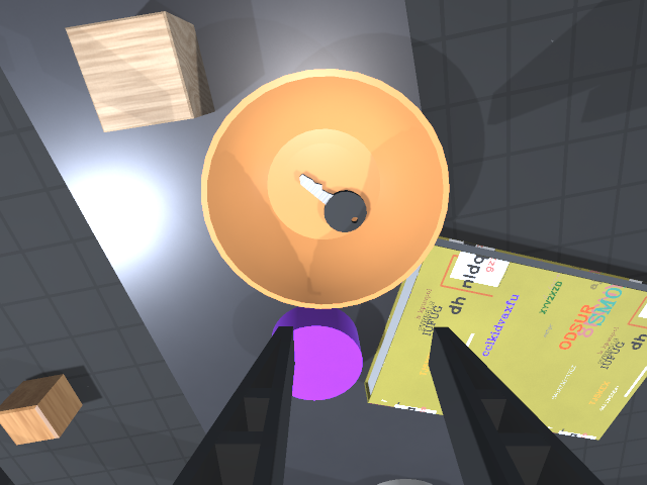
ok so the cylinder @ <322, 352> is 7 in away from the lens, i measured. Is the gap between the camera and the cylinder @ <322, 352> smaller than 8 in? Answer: Yes
